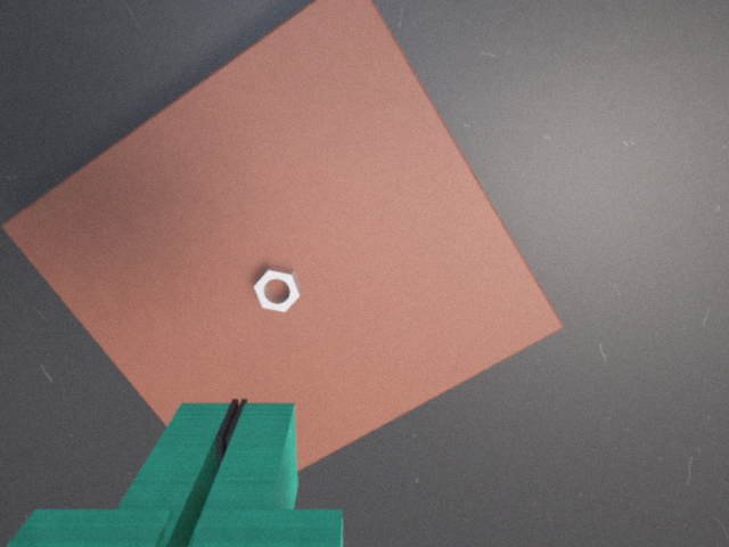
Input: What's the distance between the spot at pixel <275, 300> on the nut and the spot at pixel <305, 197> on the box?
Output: Measured in 3D, the distance from the spot at pixel <275, 300> on the nut to the spot at pixel <305, 197> on the box is 44 millimetres.
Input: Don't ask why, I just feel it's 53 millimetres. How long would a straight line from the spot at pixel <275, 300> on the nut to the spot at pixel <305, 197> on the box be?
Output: The 3D distance between the spot at pixel <275, 300> on the nut and the spot at pixel <305, 197> on the box comes to 44 millimetres.
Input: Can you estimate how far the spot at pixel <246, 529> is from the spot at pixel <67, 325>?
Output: The direct distance between the spot at pixel <67, 325> and the spot at pixel <246, 529> works out to 243 millimetres.
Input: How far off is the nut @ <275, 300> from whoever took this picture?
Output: Relative to the camera, the nut @ <275, 300> sits at a depth of 246 millimetres.
